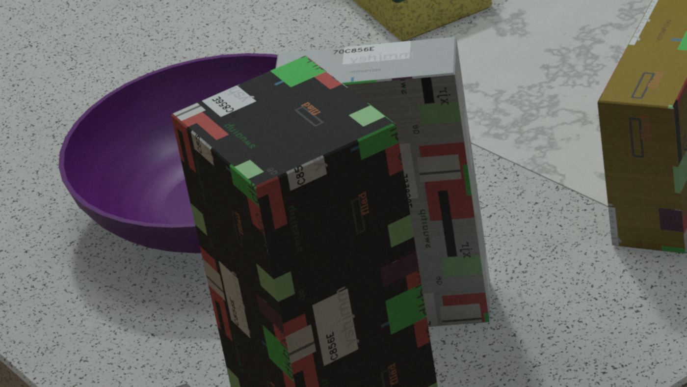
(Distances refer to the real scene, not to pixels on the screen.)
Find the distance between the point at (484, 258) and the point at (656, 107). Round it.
Approx. 12 cm
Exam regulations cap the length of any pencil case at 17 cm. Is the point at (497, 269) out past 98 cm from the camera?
Yes
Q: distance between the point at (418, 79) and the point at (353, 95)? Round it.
Approx. 13 cm
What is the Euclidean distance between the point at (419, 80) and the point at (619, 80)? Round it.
Approx. 14 cm
